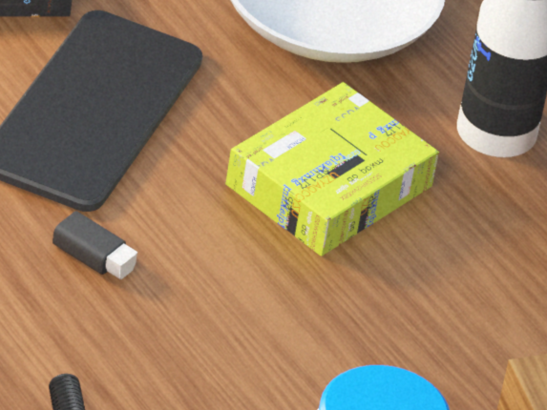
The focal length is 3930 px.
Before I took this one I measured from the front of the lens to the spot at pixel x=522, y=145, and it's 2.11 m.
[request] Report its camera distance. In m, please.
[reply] 2.11 m.
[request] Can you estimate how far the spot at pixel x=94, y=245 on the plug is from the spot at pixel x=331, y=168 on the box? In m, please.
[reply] Approx. 0.14 m.
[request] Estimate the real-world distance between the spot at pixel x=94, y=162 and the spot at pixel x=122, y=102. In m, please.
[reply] Approx. 0.05 m.
